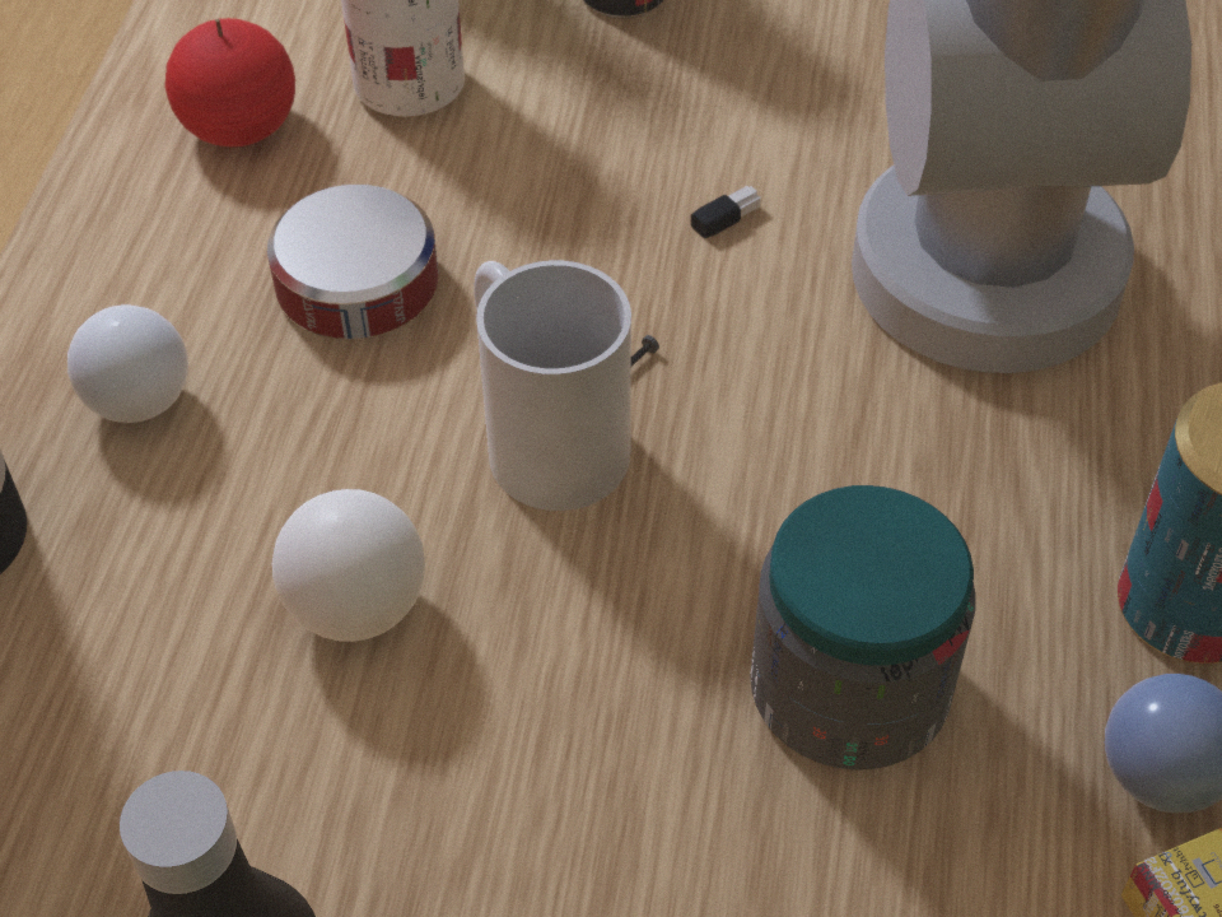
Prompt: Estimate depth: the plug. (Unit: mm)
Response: 990 mm.

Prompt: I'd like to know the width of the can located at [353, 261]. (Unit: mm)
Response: 82 mm.

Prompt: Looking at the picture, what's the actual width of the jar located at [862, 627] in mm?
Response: 85 mm.

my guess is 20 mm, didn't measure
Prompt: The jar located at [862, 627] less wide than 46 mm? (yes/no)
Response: No.

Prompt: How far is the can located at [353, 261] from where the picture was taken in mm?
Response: 935 mm.

